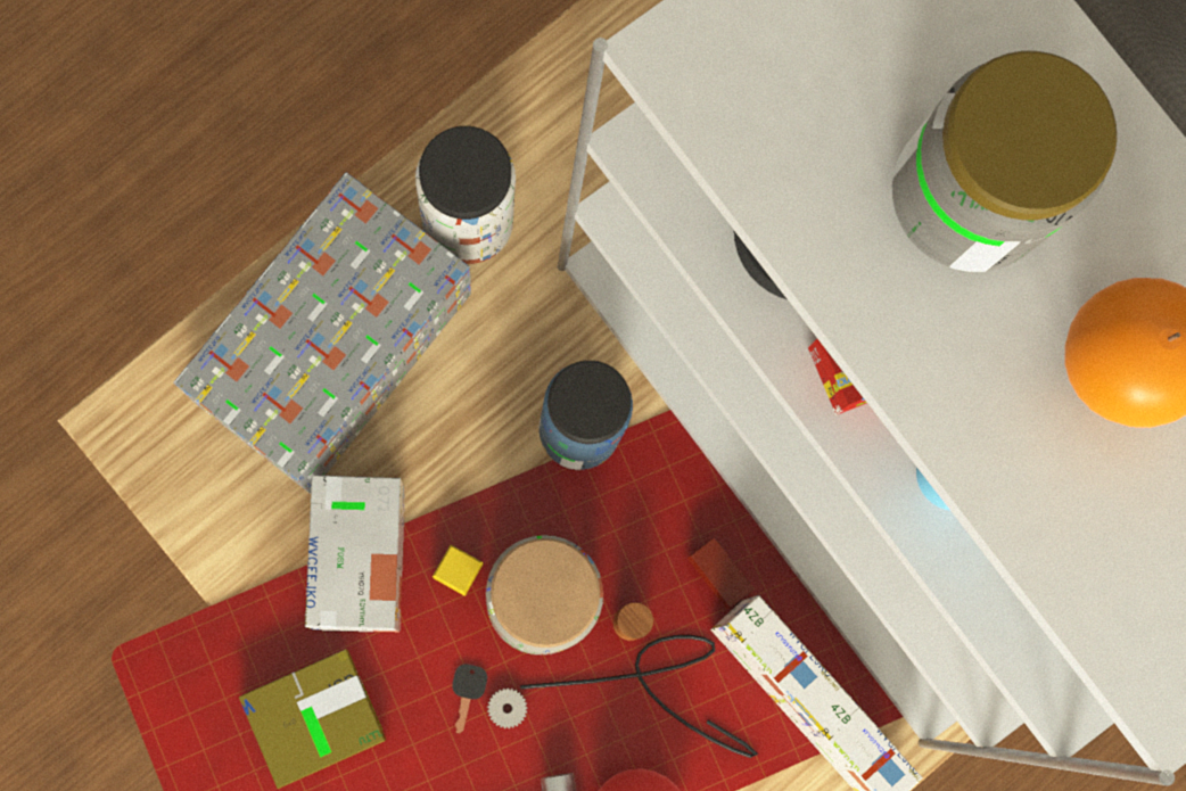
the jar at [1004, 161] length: 5 inches
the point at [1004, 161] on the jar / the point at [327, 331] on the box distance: 25.5 inches
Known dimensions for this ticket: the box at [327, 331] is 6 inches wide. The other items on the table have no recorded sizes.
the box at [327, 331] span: 9.2 inches
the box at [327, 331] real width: 6 inches
